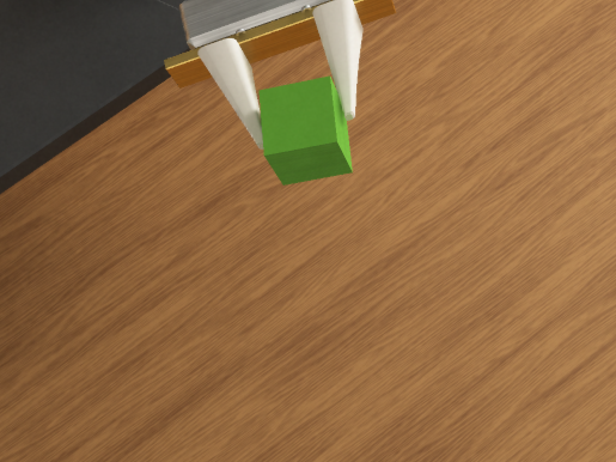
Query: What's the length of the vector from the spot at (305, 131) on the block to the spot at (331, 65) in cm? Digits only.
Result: 4.1
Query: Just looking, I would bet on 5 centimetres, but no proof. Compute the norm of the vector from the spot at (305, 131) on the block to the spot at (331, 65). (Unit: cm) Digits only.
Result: 4.1
